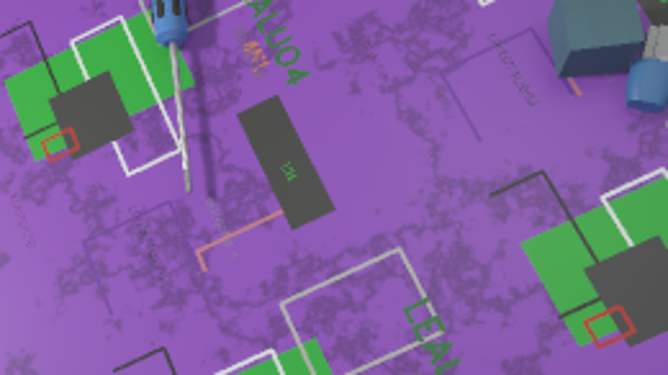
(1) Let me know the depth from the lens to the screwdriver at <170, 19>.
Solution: About 15.3 inches
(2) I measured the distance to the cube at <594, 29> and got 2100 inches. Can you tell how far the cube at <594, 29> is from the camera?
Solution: That 2100 inches doesn't fit this picture. I'd estimate 14.3 inches.
